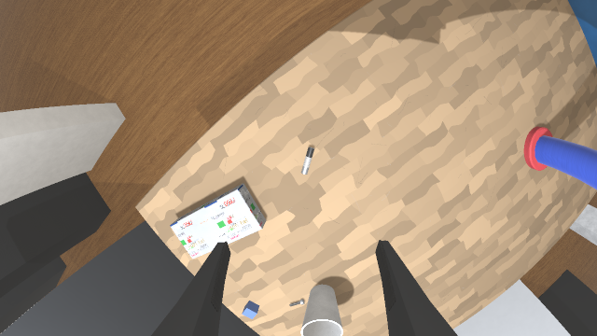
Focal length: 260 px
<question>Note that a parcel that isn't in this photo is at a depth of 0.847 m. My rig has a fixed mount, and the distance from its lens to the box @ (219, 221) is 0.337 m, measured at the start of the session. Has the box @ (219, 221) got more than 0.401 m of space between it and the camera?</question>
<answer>no</answer>
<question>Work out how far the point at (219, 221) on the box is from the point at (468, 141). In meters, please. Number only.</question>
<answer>0.371</answer>
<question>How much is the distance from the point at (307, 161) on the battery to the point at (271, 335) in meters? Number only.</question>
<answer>0.348</answer>
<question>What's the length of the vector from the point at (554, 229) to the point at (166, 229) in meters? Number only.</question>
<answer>0.745</answer>
